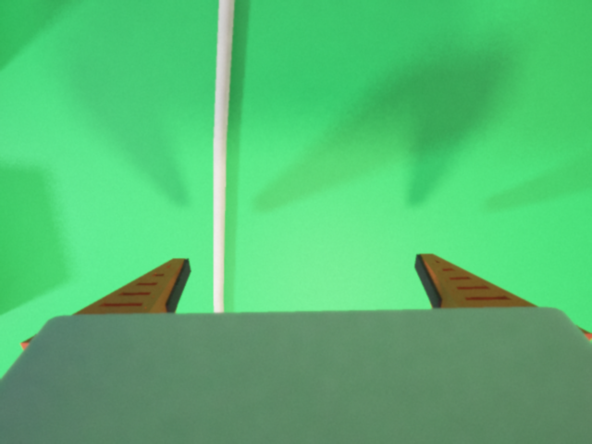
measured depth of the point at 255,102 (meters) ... 0.13
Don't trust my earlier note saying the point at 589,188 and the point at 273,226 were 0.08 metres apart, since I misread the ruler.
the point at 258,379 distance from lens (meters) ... 0.06
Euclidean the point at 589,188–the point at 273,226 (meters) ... 0.12
